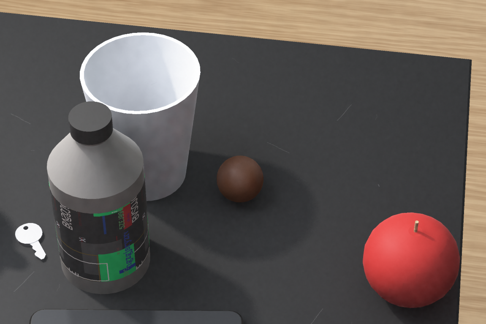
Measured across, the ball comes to 37mm.
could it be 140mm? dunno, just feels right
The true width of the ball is 37mm.
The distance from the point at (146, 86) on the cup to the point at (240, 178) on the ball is 110mm.
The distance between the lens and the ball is 1029mm.
